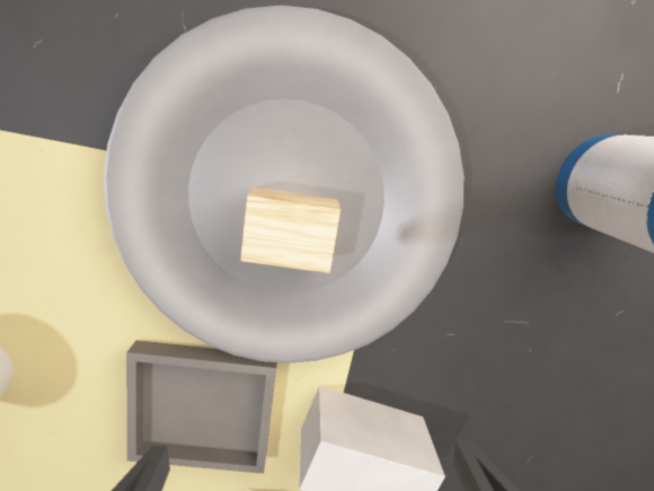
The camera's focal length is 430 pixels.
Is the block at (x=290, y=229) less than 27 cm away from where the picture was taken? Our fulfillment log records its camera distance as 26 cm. Yes.
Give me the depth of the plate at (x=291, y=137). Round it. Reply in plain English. The camera is 28 cm from the plate at (x=291, y=137).
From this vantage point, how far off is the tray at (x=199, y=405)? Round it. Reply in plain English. The depth is 33 cm.
